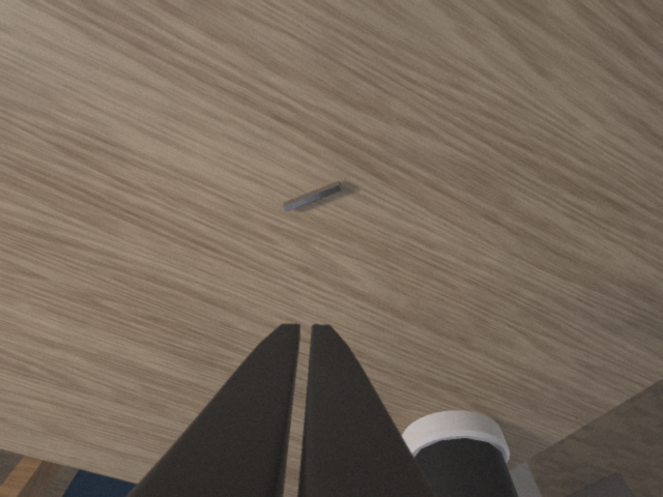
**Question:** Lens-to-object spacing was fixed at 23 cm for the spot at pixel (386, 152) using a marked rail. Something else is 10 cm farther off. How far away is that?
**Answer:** Going by the figure you gave, it's 33 cm.

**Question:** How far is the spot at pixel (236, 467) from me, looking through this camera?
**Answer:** That's 10 cm.

